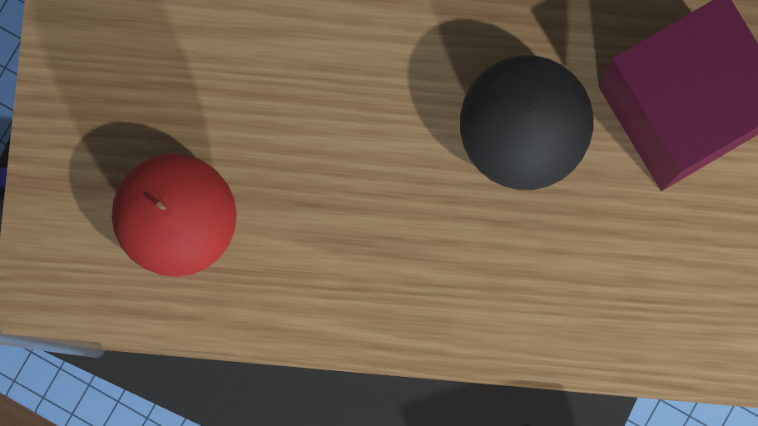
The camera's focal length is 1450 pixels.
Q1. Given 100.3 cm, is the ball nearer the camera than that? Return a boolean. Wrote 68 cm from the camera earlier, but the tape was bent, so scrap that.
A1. true

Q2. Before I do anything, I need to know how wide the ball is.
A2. My estimate is 6.4 cm.

